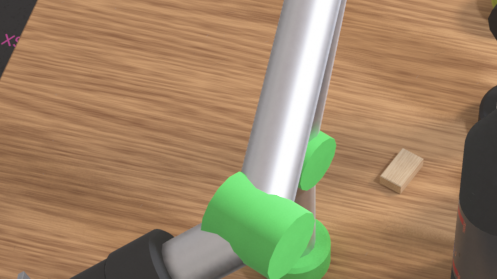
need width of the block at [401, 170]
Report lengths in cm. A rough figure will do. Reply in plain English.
3 centimeters or so.
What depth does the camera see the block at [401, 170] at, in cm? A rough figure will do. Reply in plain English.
Depth: 191 centimeters.
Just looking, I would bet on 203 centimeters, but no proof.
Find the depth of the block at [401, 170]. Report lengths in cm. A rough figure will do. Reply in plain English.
I'd estimate 191 centimeters.
